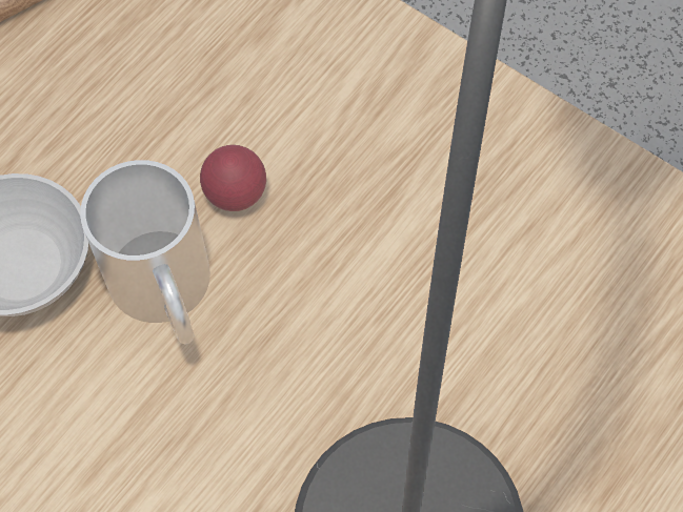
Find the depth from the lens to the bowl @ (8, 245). 859 millimetres
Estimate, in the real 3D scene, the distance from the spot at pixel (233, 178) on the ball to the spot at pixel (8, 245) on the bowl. 153 millimetres
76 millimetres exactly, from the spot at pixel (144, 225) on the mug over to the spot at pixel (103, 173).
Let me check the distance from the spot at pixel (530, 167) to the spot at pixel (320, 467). 255 millimetres
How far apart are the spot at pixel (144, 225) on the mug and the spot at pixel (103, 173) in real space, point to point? 76 millimetres
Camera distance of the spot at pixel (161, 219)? 852 millimetres
